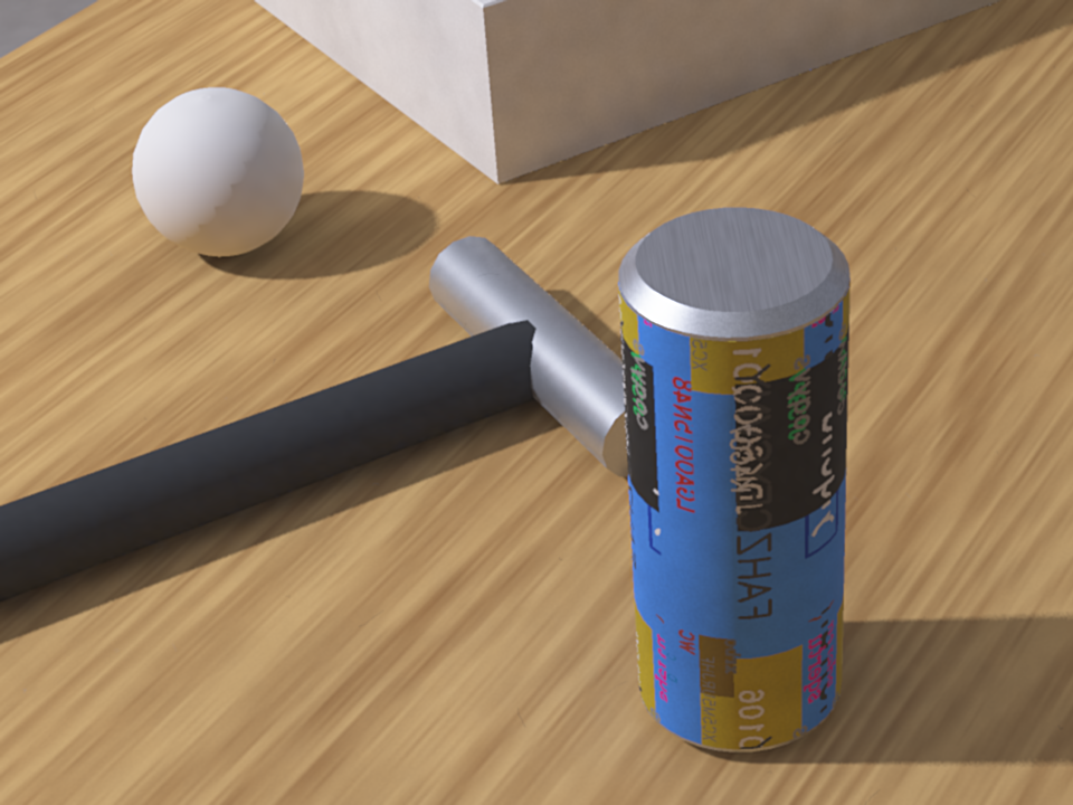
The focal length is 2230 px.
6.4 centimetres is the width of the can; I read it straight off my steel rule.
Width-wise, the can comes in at 6.4 centimetres.
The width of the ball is 6.9 centimetres.
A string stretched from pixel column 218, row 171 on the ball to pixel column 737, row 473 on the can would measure 36.1 centimetres.
